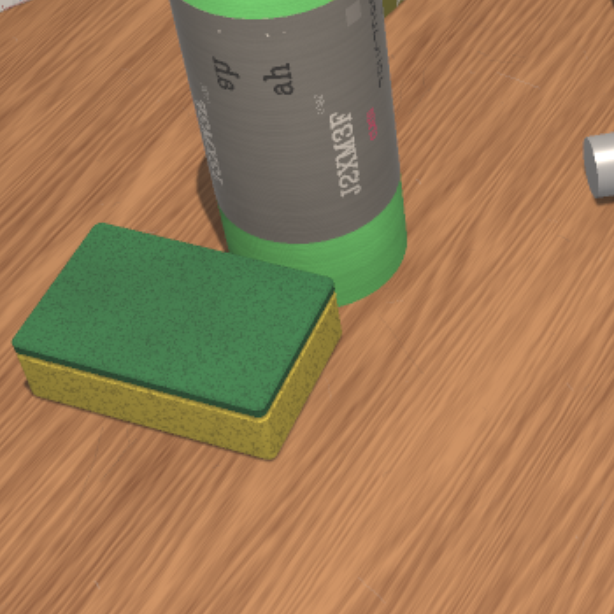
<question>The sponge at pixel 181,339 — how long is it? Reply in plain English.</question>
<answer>I'd say 4.4 inches.</answer>
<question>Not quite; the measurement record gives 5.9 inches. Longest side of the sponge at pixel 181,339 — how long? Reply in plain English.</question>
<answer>No need to estimate: it's 5.9 inches.</answer>
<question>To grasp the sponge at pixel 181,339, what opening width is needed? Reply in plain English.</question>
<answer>3.9 inches</answer>
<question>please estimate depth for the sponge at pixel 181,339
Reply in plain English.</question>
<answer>The camera is 30.4 inches from the sponge at pixel 181,339.</answer>
